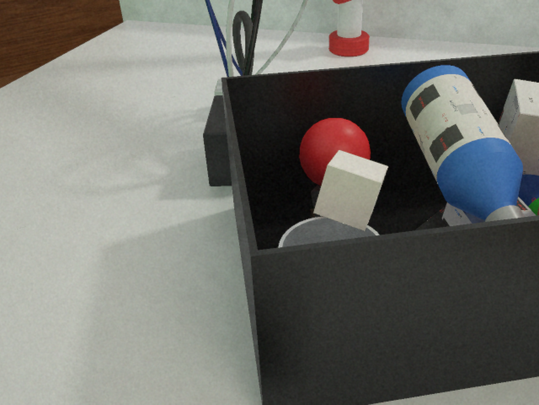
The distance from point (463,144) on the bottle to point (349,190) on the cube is 10.6cm.
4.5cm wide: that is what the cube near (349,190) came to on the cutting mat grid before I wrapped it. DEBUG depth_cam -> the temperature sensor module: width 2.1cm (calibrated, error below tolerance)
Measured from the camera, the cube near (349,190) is 43.7cm away.
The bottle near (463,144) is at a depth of 45.5cm.
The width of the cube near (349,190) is 4.5cm.
